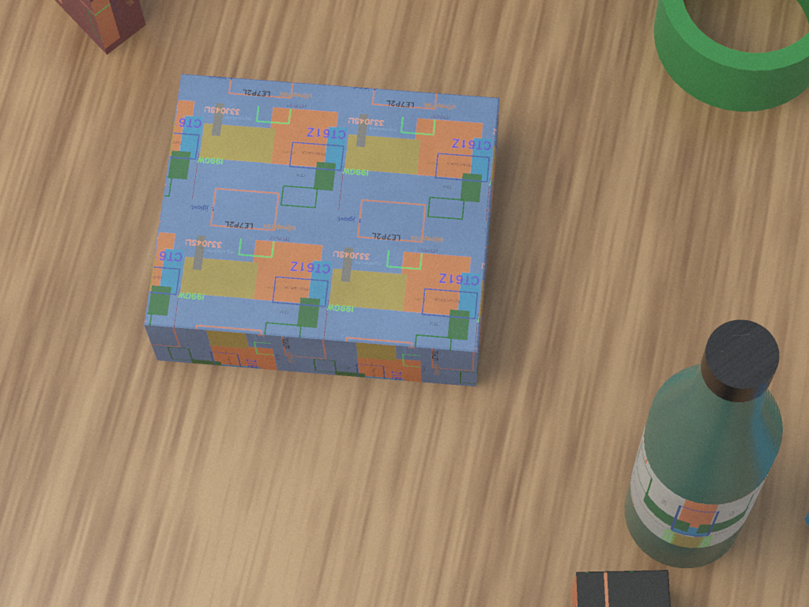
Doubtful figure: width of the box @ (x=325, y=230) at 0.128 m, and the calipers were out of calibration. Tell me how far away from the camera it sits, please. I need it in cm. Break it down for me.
True size ~ 16.8 cm
Endpoints: (161, 215), (488, 242)
Apparent size = sqrt((488 - 161)**2 + (242 - 215)**2) = 328 px
Focal length ~ 2120 px
Depth = focal length * true size / apparent size = 2120 * 16.8 / 328 = 108.6 cm
